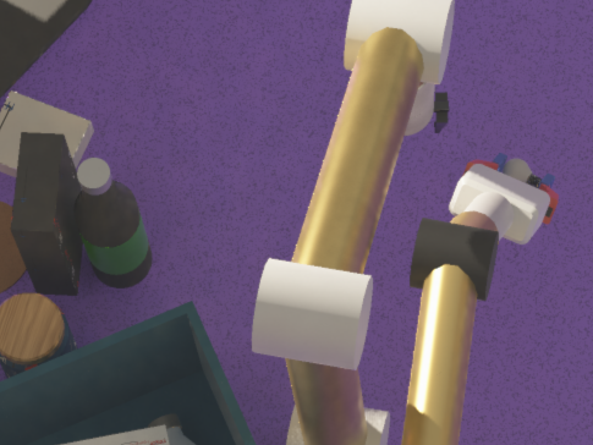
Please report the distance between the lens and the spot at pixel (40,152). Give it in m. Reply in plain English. Depth: 3.02 m.
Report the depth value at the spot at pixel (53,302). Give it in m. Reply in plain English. The spot at pixel (53,302) sits about 3.04 m away.
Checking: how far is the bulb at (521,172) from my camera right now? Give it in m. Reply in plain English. Close to 3.06 m.
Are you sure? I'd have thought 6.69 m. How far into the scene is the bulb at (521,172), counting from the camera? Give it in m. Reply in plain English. Its depth is about 3.06 m.
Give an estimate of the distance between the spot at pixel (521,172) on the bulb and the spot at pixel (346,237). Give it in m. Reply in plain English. I get 0.46 m.
